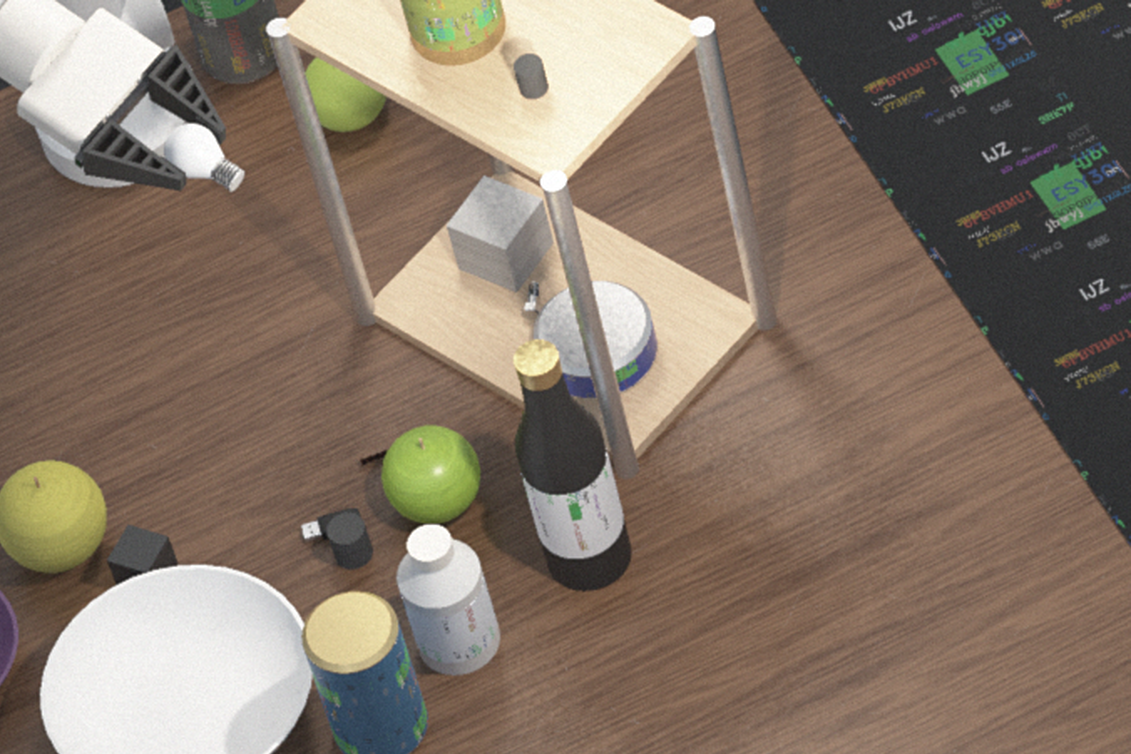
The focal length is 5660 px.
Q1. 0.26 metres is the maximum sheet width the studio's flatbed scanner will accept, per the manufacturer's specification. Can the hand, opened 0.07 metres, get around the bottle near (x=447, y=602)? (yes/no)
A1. yes

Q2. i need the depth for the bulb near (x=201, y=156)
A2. 3.73 metres

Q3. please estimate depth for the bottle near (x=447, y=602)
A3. 3.83 metres

